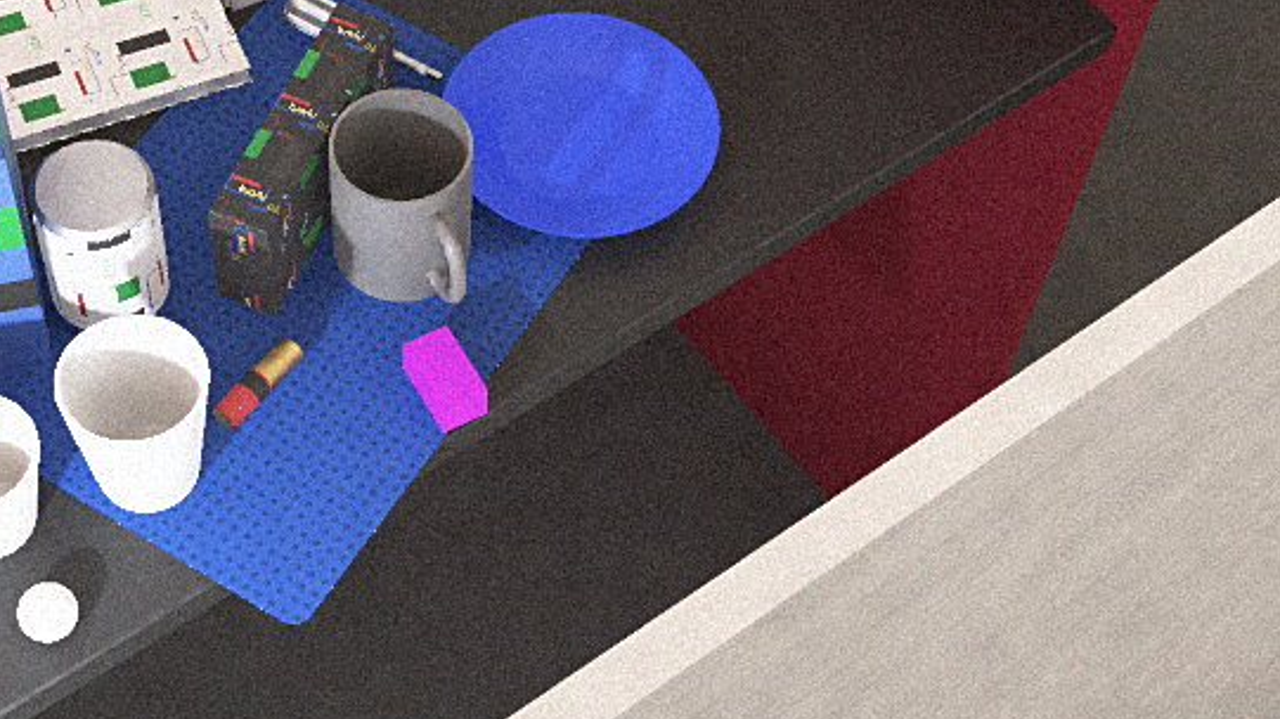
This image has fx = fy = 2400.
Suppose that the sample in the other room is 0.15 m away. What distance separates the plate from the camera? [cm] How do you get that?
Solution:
Real size ~ 16.4 cm
Edges: (475, 158), (707, 84)
Apparent size = sqrt((707 - 475)**2 + (158 - 84)**2) = 244 px
Distance from the camera = focal length * real size / apparent size = 2400 * 16.4 / 244 = 161.3 cm
